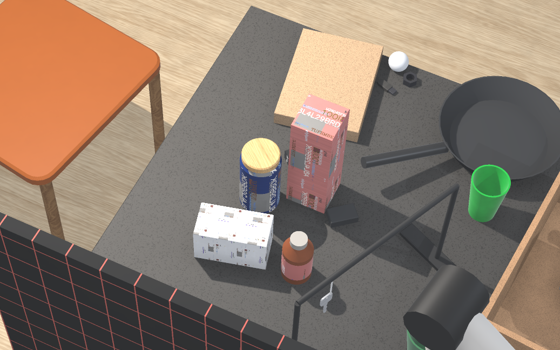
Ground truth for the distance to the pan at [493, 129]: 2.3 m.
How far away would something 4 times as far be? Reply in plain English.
Going by the figure you gave, it's 9.2 m.
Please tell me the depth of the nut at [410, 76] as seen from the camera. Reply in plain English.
Seen from the camera, the nut at [410, 76] lies at a depth of 2.36 m.
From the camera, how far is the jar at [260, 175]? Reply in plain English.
The jar at [260, 175] has a depth from the camera of 2.07 m.
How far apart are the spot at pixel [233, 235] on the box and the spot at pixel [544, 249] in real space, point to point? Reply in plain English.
The segment joining the spot at pixel [233, 235] on the box and the spot at pixel [544, 249] has a length of 0.56 m.
